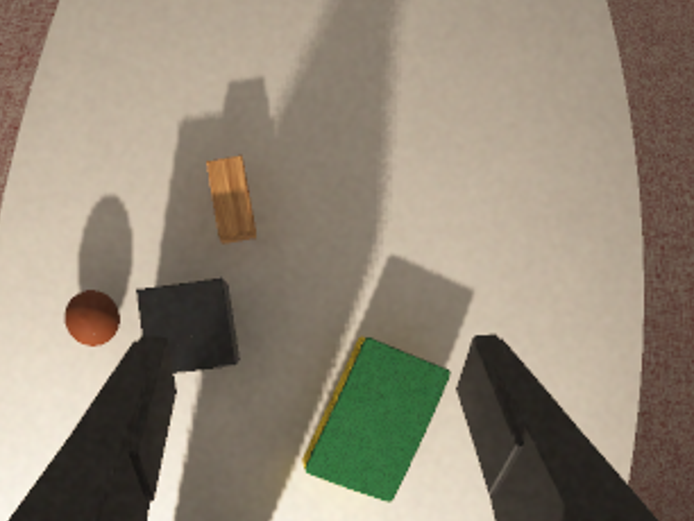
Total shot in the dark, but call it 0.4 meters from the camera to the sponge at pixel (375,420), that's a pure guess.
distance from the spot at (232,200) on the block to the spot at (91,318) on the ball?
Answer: Around 0.134 meters, point to point.
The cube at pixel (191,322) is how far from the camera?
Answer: 0.323 meters.
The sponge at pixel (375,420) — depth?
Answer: Looks like 0.362 meters.
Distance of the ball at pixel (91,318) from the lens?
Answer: Close to 0.328 meters.
